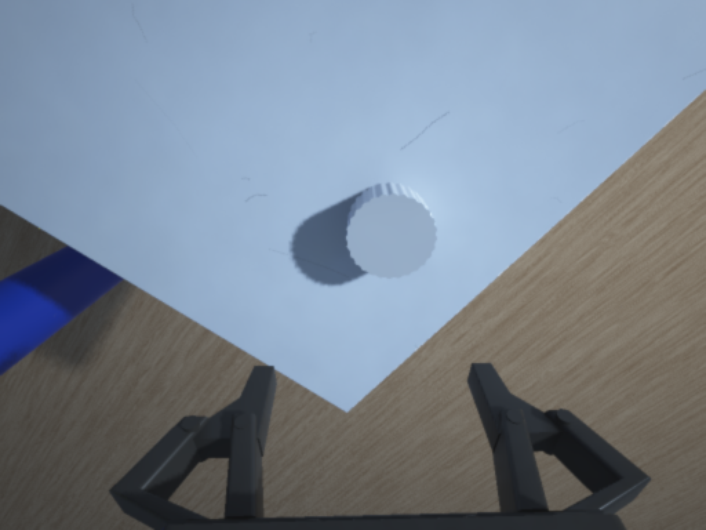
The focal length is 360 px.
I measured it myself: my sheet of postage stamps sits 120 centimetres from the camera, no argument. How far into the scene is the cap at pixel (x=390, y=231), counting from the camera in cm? Along the camera's viewing axis, the cap at pixel (x=390, y=231) is 23 centimetres out.
